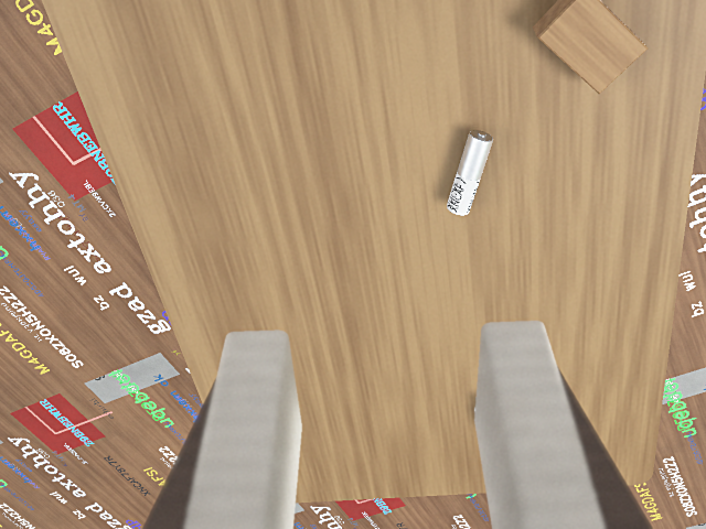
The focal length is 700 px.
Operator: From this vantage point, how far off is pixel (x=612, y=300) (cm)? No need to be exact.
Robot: 47
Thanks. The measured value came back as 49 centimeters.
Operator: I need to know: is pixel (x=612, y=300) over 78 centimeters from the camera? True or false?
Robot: False.
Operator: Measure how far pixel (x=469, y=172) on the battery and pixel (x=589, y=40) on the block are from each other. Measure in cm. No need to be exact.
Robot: 10
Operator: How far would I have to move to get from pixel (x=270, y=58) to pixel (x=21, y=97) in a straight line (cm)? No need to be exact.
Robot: 16
